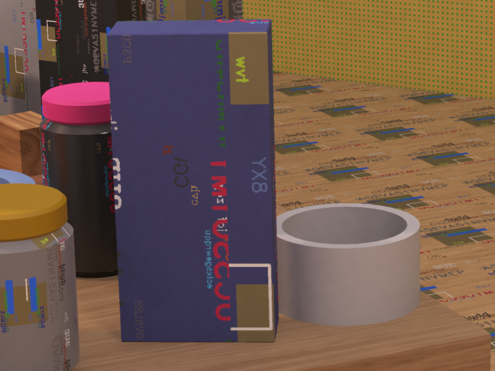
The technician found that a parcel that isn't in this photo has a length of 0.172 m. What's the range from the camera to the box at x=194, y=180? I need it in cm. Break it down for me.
Physical size ≈ 18.6 cm
Edge pixels: (189, 20), (196, 341)
Size in the image = √((196 - 189)² + (341 - 20)²) = 321 px
Focal length ≈ 1890 px
Distance = focal length × physical size / size in the image = 1890 × 18.6 / 321 = 109.5 cm
